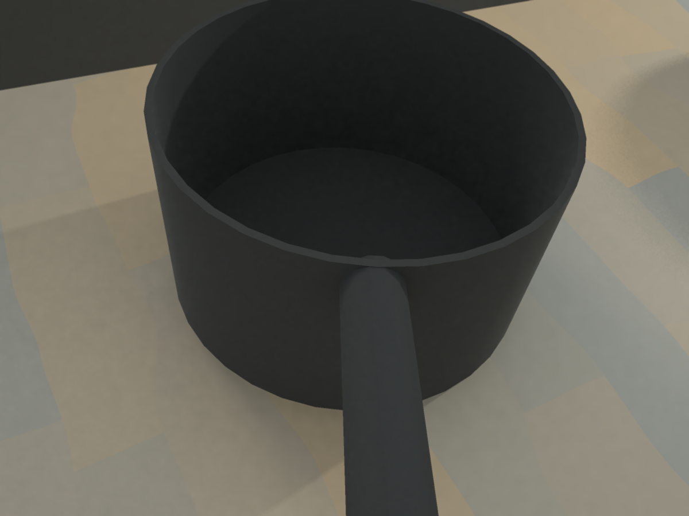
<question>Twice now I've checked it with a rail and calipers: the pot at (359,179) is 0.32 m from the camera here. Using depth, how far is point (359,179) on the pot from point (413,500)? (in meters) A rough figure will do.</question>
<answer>0.2 m</answer>
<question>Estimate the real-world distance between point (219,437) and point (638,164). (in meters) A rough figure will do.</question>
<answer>0.24 m</answer>
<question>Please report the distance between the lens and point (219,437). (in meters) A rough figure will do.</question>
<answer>0.24 m</answer>
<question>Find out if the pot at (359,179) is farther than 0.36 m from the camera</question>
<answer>nope</answer>
